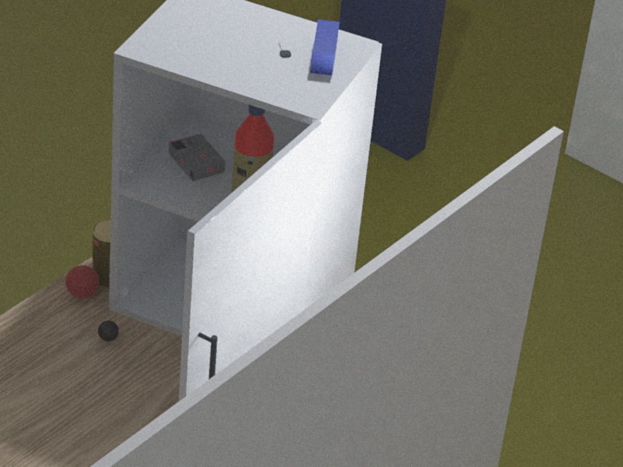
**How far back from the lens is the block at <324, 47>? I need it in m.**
3.44 metres

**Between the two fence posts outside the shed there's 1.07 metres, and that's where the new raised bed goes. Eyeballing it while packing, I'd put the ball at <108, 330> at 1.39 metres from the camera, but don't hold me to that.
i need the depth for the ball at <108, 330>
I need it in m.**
3.73 metres

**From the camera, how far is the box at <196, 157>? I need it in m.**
3.67 metres

